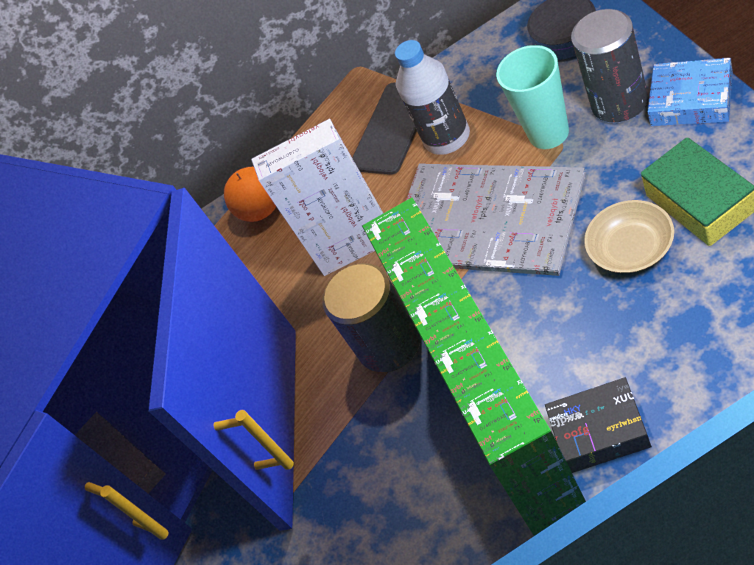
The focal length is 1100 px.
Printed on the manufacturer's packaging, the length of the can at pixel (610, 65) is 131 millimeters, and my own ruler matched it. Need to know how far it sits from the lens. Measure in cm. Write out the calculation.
True span: about 13.1 cm (from the question)
Endpoints: (596, 11), (624, 121)
Span in pixels = sqrt((624 - 596)^2 + (121 - 11)^2) = 114 px
Depth = focal length * true span / span in pixels = 1100 * 13.1 / 114 = 126.4 cm
